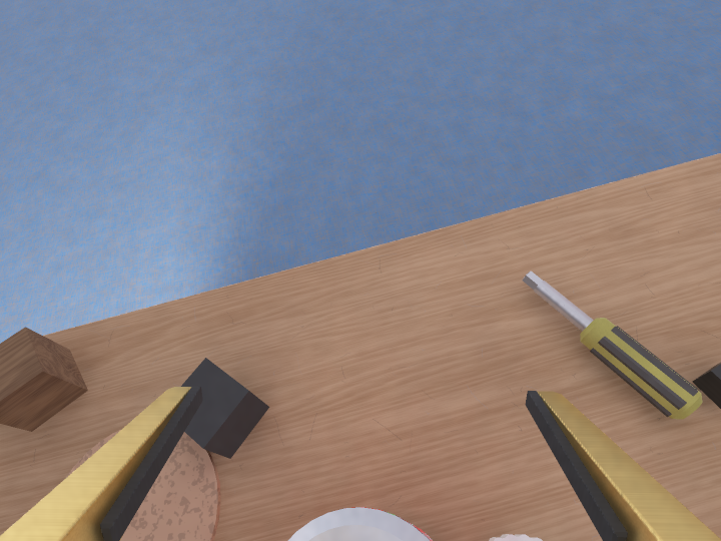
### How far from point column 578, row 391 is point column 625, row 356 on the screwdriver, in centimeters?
approximately 3.2 cm

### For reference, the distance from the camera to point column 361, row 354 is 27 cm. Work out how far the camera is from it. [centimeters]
27 cm

